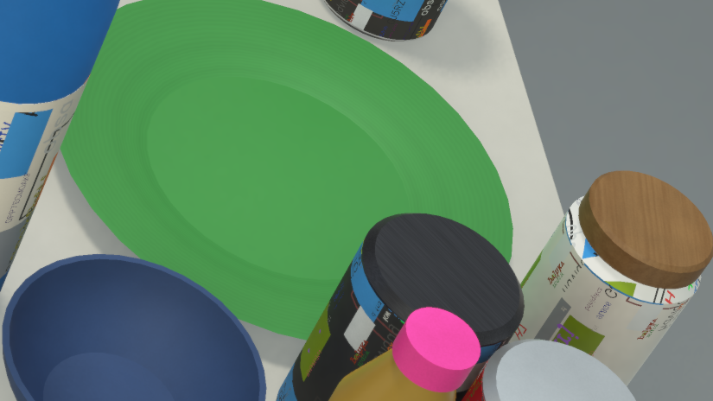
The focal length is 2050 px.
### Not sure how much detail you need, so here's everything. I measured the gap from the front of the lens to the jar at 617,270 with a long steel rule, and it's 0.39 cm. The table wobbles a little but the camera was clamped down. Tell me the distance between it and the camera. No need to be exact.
It looks closer to 93 cm, so I'd double-check that 0.39 cm.

